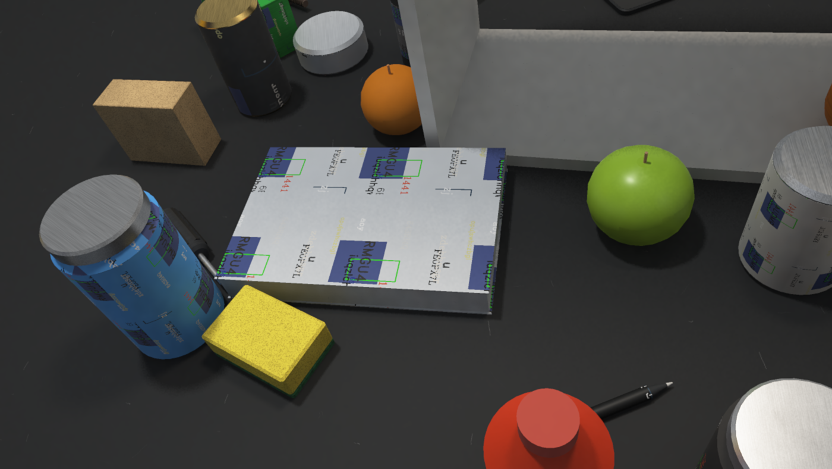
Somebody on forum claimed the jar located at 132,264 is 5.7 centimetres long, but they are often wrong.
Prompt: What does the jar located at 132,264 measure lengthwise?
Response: Estimated 15 centimetres.

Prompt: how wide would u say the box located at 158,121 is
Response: My estimate is 10.9 centimetres.

